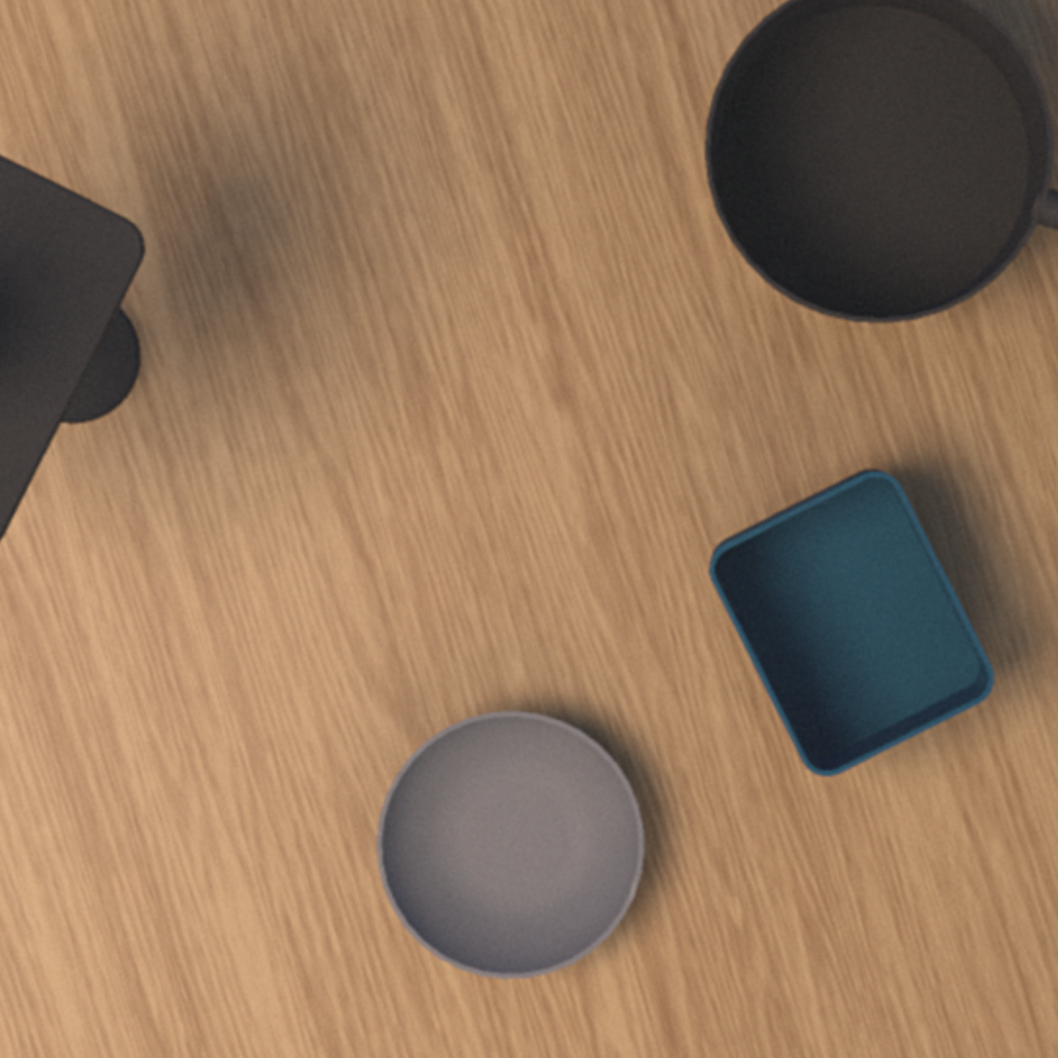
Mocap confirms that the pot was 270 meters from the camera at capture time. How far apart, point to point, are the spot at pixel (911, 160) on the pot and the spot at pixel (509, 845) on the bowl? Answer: Around 0.48 meters.
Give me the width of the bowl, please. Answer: Around 0.16 meters.
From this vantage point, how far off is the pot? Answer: Roughly 2.16 meters. The 270 meters figure must have the wrong number or unit.
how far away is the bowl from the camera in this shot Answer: Around 2.16 meters.
